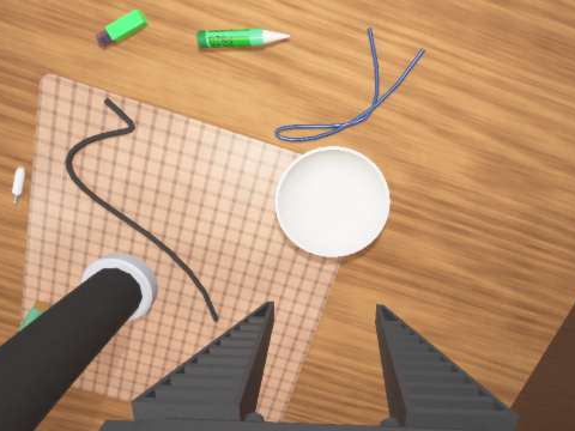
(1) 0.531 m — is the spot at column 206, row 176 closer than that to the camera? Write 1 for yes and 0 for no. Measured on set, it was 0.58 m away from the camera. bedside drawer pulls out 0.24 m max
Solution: 0
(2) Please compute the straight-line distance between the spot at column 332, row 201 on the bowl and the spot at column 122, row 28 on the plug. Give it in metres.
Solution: Around 0.373 m
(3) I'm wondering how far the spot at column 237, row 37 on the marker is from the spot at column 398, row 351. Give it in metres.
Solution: Around 0.465 m
